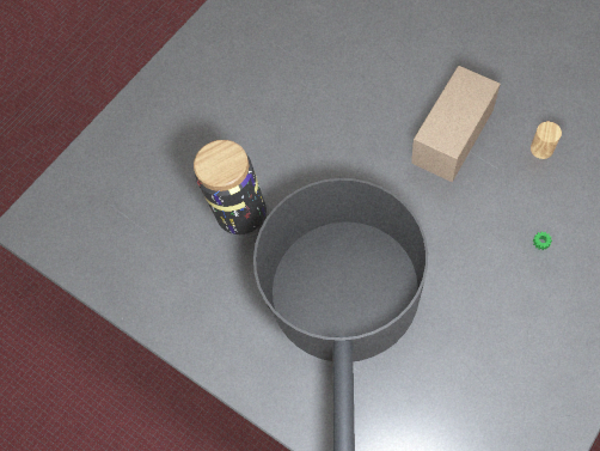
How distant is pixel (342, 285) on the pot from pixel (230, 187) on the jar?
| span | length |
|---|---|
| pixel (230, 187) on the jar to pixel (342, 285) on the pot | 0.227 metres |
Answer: 0.227 metres, as you mentioned.
